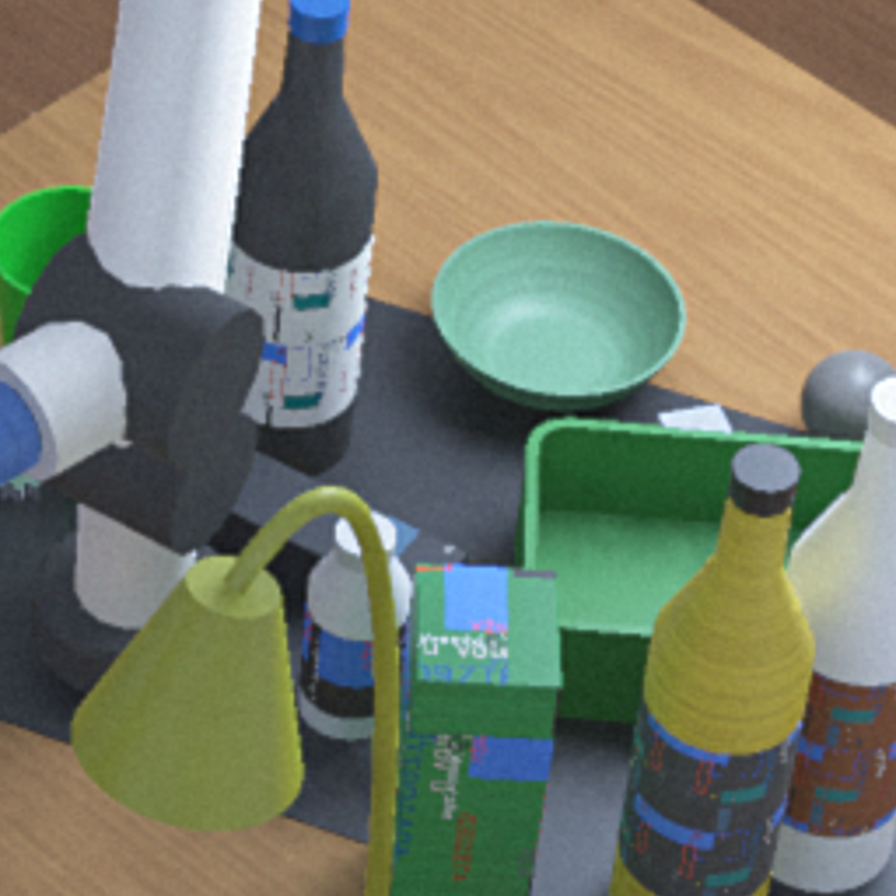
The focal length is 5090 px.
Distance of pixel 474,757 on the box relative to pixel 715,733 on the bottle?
0.11m.
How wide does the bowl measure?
0.13m.
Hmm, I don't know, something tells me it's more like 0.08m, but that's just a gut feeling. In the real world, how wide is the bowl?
0.13m.
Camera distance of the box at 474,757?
2.37m.
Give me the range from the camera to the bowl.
2.8m.
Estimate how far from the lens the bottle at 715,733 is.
2.36m.
